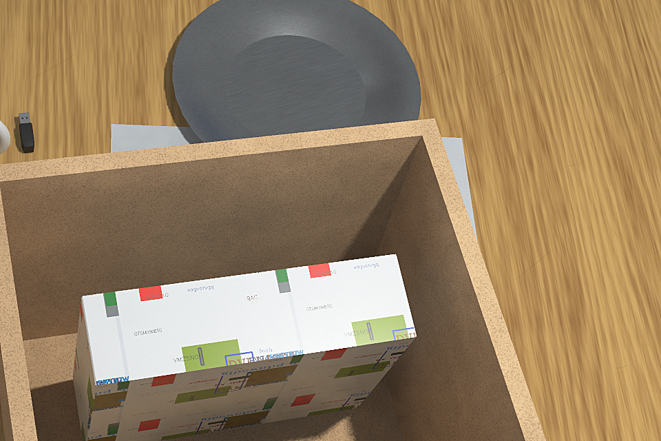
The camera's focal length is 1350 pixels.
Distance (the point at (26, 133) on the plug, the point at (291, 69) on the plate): 23.9 cm
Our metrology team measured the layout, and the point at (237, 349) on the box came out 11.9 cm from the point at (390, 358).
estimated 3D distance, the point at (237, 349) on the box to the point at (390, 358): 11.9 cm
